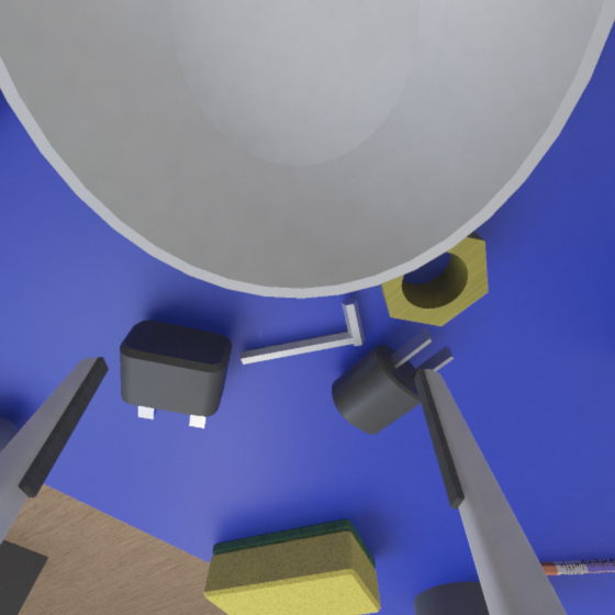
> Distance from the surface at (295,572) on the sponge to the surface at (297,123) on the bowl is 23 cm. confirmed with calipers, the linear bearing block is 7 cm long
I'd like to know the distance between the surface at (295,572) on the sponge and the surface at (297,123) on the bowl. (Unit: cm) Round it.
23 cm
